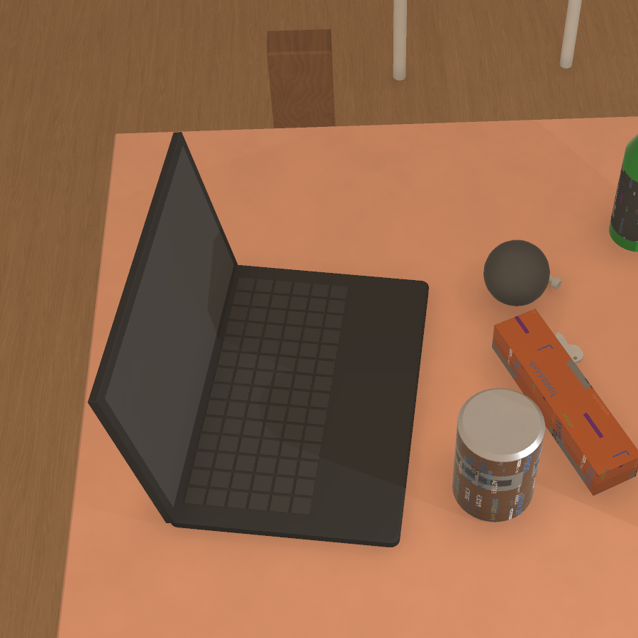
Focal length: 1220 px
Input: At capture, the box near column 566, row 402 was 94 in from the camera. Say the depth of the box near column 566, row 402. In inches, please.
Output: 94 in.
